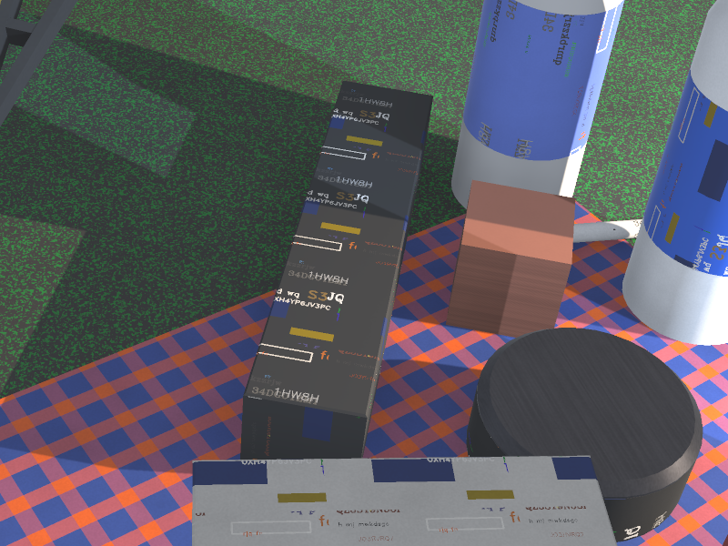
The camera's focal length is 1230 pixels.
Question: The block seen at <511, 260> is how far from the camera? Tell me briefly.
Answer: Roughly 19.8 inches from the viewpoint.

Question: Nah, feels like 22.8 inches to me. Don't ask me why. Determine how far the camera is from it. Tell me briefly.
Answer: 19.8 inches.

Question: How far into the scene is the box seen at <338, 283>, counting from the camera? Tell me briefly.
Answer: 19.1 inches from the camera.

